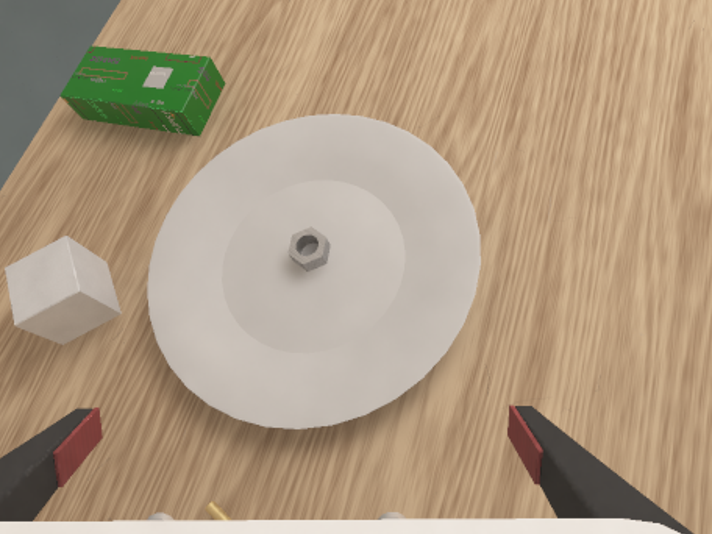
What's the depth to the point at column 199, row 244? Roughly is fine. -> roughly 40cm
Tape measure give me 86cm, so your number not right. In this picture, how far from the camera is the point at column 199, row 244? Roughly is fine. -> 86cm
